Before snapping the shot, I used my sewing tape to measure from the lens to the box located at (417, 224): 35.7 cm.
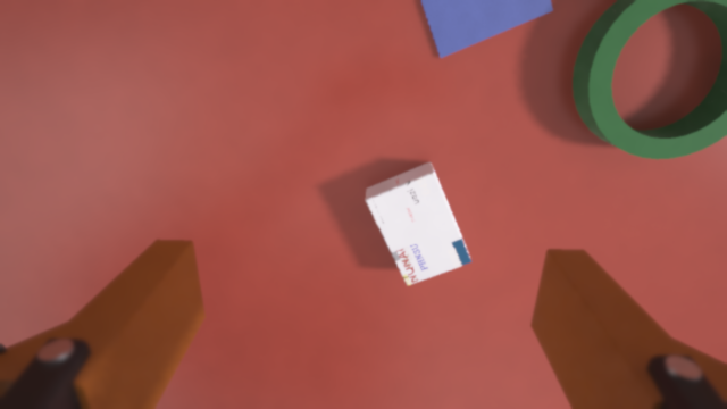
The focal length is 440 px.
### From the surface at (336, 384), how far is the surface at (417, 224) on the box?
21.5 cm

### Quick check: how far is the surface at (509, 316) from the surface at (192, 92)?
34.8 cm

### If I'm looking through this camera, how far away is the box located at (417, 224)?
It's 35.7 cm away.

